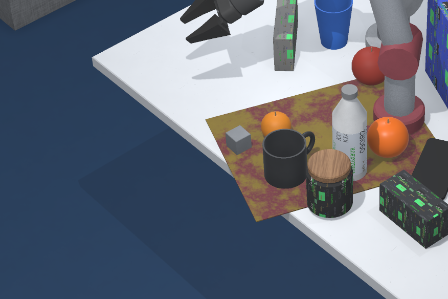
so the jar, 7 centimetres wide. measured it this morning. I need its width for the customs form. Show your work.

Physical size ~ 7.0 cm (your figure)
So the width is 7.0 cm.
